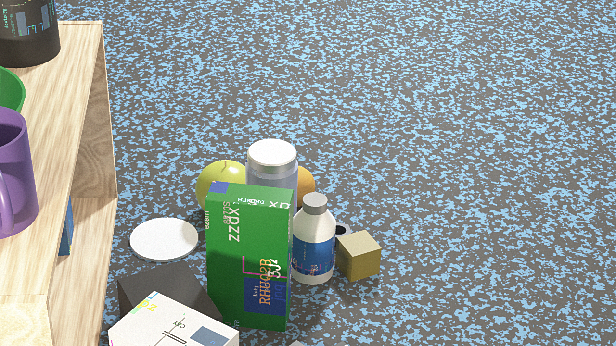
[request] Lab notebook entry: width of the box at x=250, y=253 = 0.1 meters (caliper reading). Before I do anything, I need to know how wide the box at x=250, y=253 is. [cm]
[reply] 10 cm
